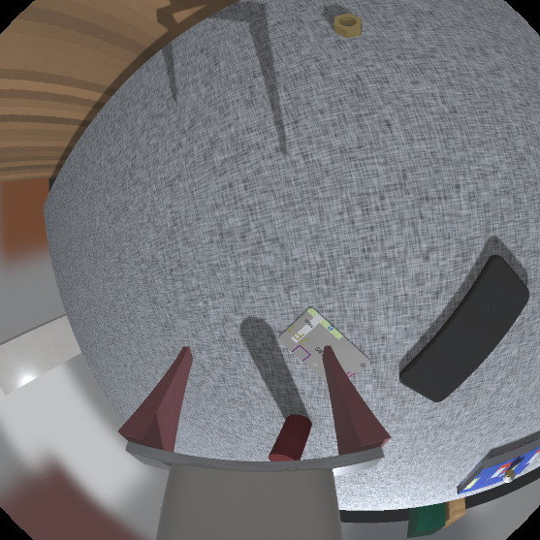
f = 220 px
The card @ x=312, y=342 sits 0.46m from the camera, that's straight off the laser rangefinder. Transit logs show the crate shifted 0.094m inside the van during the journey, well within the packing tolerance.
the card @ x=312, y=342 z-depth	0.46m
